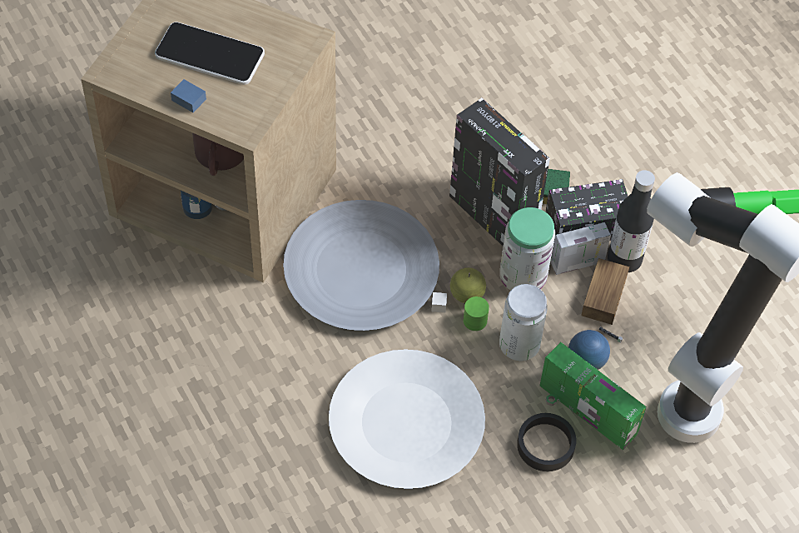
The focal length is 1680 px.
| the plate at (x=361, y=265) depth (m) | 2.82 |
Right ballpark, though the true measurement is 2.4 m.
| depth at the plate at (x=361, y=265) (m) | 2.4 |
